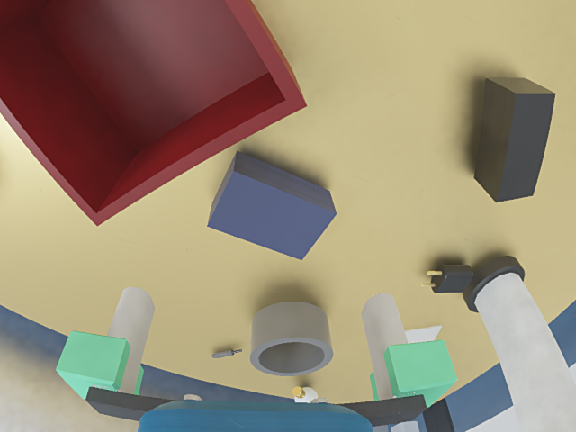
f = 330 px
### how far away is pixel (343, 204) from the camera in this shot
28.5 centimetres.

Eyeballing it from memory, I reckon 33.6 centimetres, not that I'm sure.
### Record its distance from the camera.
28.5 centimetres.

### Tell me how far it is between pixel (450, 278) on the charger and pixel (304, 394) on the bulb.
30.6 centimetres.

